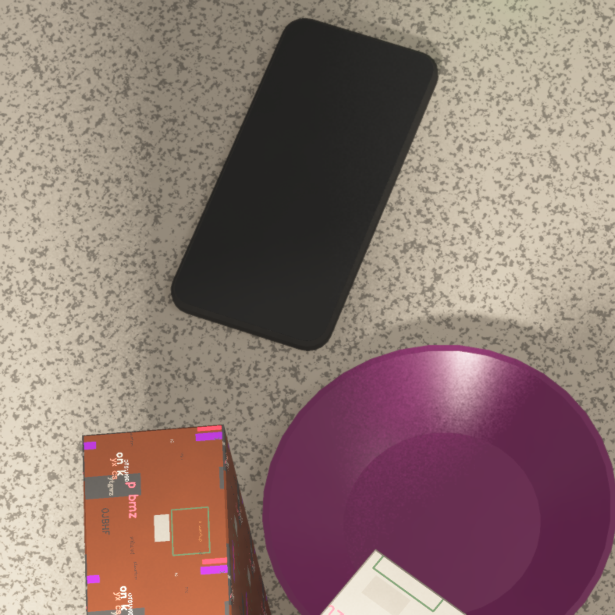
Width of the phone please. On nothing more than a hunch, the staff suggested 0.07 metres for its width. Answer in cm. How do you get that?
Distance ≈ 166.5 cm
Edge pixels: (230, 151), (381, 215)
Span in pixels = √((381 − 230)² + (215 − 151)²) = 164 px
Focal length ≈ 3680 px
Physical span = distance × span in pixels ÷ focal length = 166.5 × 164 ÷ 3680 = 7.4 cm
